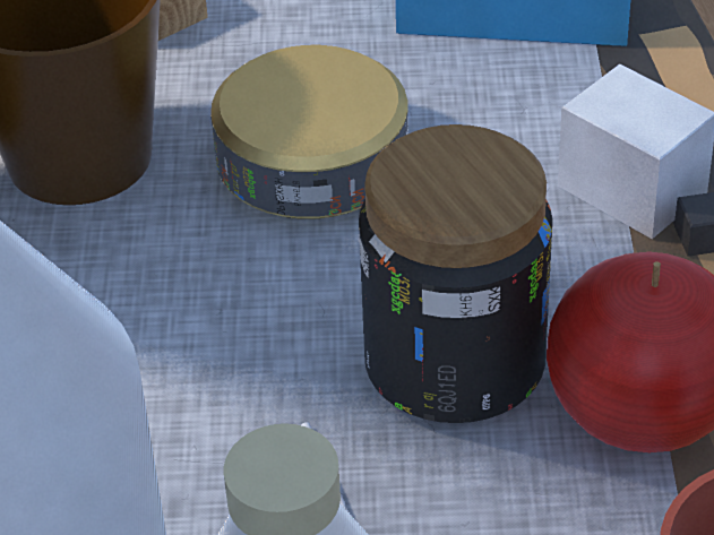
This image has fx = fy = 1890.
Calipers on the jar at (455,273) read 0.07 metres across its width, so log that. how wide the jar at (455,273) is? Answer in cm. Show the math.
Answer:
Real span ≈ 7.0 cm (given)
No estimate is needed, so the answer is 7.0 cm.
